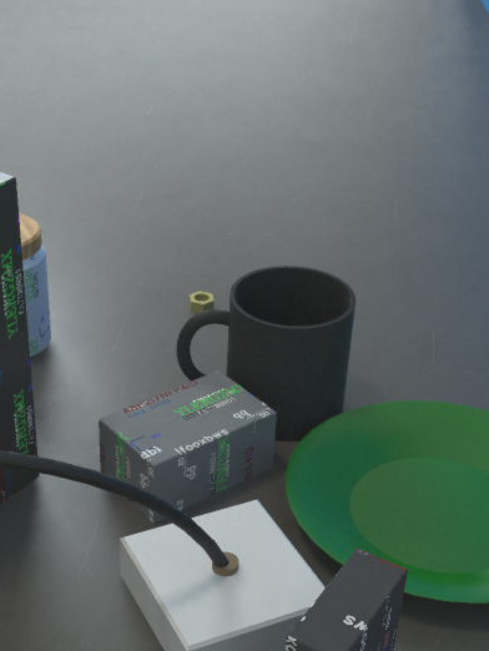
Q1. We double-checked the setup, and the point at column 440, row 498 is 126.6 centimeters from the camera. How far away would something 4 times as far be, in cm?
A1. That would be 506.4 centimeters.

